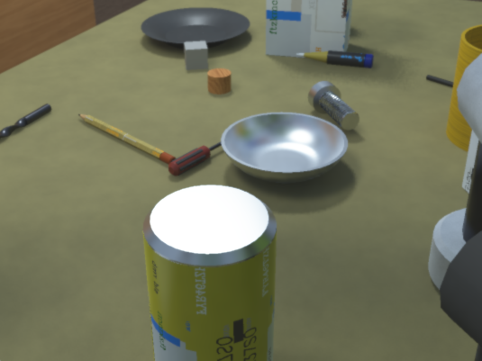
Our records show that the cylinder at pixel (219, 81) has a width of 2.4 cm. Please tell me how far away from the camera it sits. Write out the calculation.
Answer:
Real size = 2.4 cm (as stated)
Endpoints: (208, 81), (231, 81)
Size in pixels = 231 - 208 = 23 px
Focal length: about 690 px
Depth = focal length * real size / size in pixels = 690 * 2.4 / 23 = 72.0 cm
